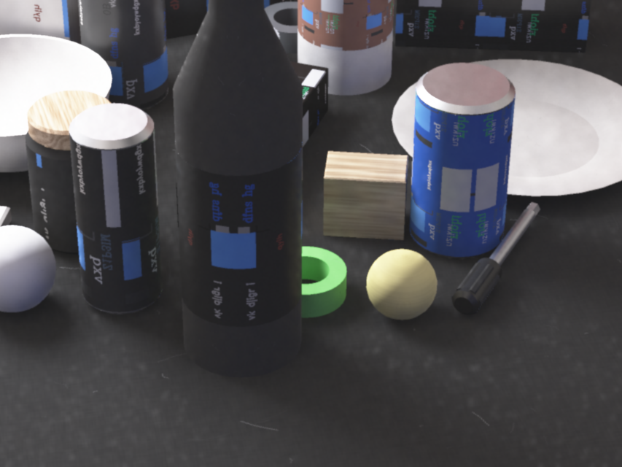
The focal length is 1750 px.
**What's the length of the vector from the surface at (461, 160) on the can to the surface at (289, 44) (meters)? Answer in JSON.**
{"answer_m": 0.329}

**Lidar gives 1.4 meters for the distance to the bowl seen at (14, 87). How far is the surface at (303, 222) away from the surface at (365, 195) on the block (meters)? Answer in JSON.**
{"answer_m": 0.061}

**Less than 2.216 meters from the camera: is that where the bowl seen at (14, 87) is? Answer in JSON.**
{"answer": true}

